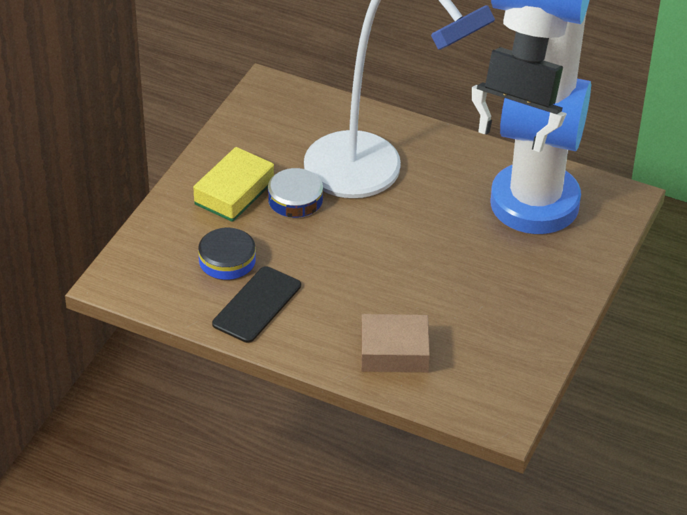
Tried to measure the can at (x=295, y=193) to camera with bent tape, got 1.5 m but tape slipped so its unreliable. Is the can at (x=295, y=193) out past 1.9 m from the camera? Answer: Yes
